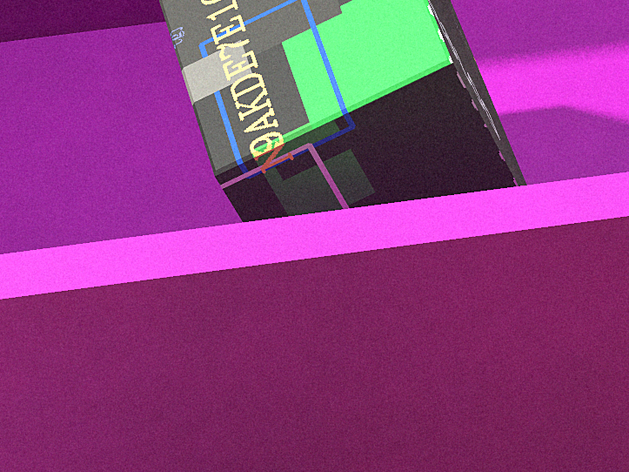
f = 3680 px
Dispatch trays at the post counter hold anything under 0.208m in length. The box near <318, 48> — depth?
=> roughly 0.837m
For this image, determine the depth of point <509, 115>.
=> roughly 0.977m
